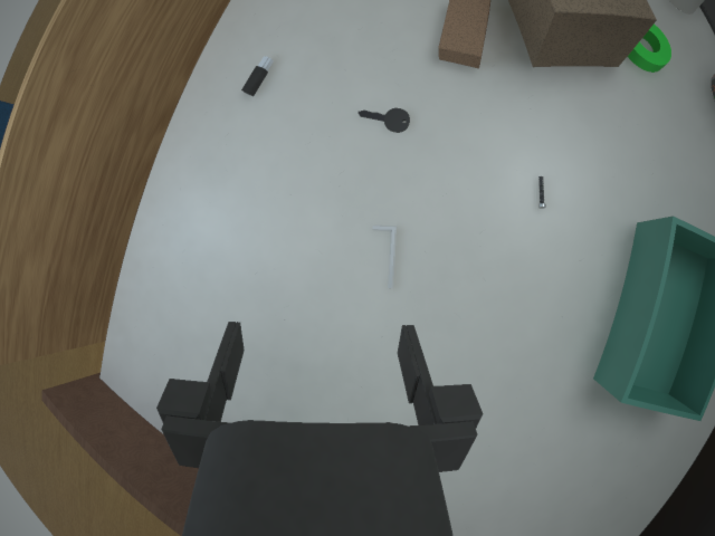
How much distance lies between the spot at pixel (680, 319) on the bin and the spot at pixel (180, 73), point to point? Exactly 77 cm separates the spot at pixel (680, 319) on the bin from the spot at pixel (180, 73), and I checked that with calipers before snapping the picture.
77 cm

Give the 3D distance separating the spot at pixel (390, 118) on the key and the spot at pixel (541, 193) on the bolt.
16.3 cm

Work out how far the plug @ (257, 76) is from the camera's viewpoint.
35.9 cm

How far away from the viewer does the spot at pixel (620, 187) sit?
29.2 cm

